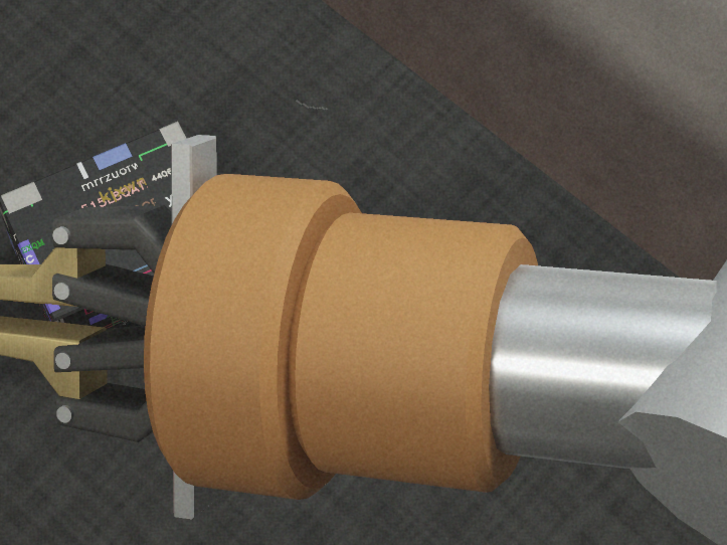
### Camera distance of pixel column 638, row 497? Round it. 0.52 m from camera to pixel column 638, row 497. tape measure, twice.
0.52 m.

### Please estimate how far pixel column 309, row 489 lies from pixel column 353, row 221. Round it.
0.05 m.

